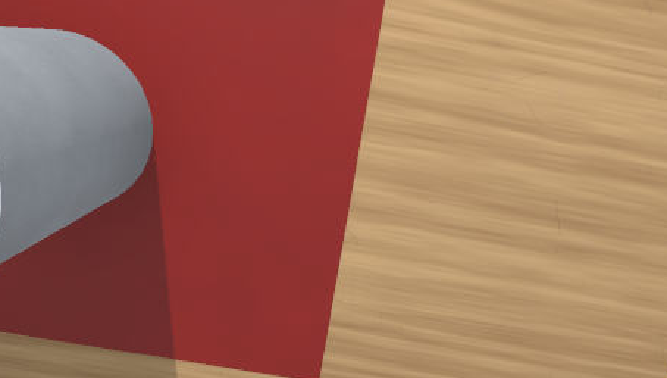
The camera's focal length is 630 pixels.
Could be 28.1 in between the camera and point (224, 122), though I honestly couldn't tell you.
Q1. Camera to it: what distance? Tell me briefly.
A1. Point (224, 122) sits about 10.9 in away.

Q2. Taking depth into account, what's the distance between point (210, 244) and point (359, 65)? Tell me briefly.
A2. Roughly 4.1 in in a straight line.

